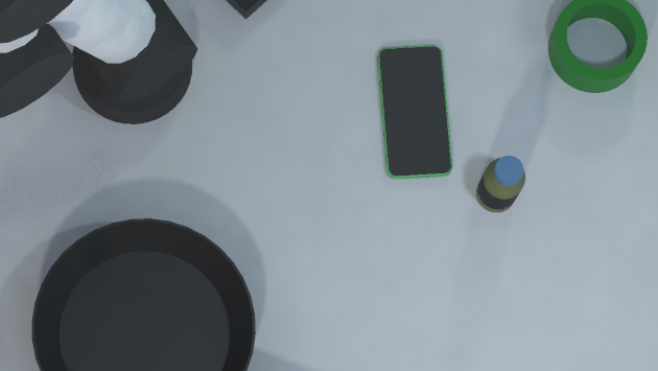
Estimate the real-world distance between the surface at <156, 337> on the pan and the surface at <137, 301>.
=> 0.04 metres
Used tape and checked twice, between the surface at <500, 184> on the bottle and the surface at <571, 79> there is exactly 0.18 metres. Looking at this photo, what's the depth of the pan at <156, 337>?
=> 2.26 metres
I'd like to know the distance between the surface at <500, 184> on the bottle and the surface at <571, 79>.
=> 0.18 metres
